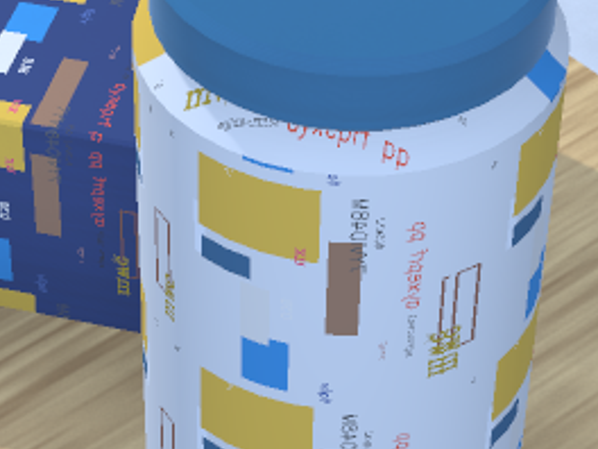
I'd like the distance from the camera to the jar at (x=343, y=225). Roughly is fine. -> Somewhere near 15 in.
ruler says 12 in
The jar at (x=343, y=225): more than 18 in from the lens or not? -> No
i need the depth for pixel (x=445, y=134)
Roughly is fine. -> 12 in from the camera.
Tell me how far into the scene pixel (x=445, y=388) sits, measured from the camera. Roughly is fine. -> 13 in.
